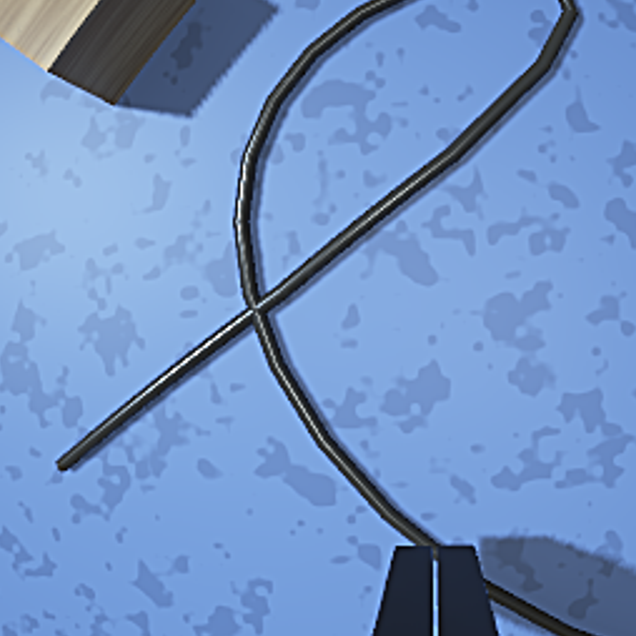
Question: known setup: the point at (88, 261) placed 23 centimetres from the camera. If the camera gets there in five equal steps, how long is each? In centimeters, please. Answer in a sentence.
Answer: Going by the figure you gave, it's 4.6 centimetres.

